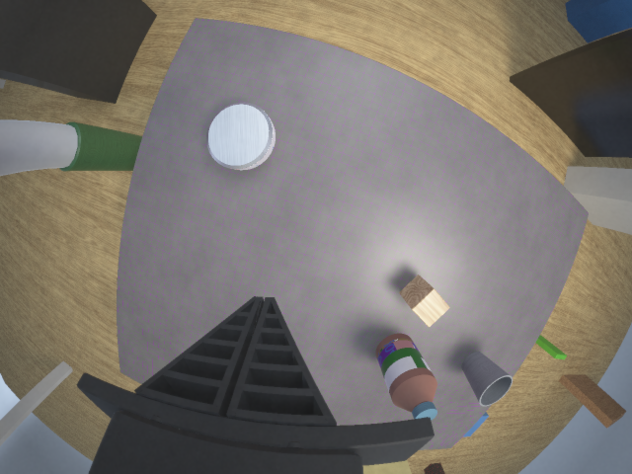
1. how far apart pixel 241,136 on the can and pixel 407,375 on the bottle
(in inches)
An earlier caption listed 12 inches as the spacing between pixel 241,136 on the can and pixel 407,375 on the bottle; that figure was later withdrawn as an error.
14.3 inches
